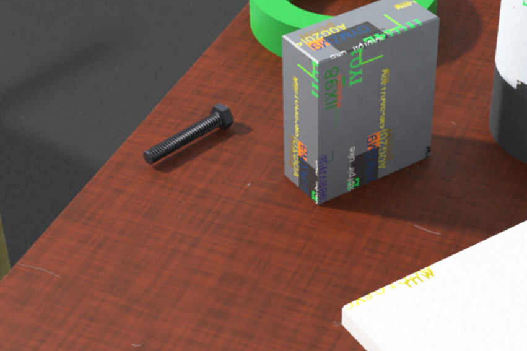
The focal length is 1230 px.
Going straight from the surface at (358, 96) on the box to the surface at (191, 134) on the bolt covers 10.4 centimetres.
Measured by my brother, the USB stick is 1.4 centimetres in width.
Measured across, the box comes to 7.6 centimetres.
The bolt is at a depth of 63.9 centimetres.
